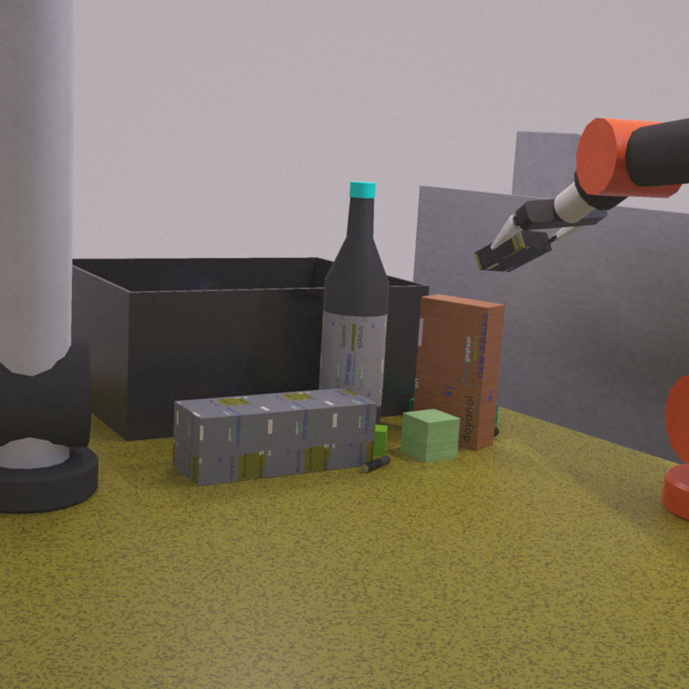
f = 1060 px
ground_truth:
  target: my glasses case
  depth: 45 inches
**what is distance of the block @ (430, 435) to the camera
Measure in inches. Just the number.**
46.5

